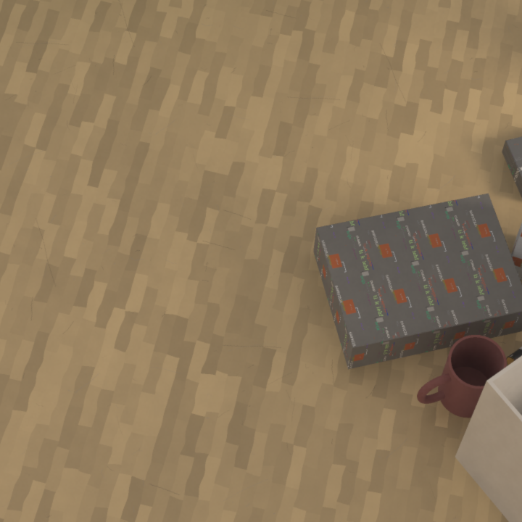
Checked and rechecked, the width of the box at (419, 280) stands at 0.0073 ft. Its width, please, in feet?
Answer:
I think there's been a mix-up: it looks like 0.7 ft, not 0.0073 ft.
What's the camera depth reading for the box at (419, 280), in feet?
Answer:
5.5 ft
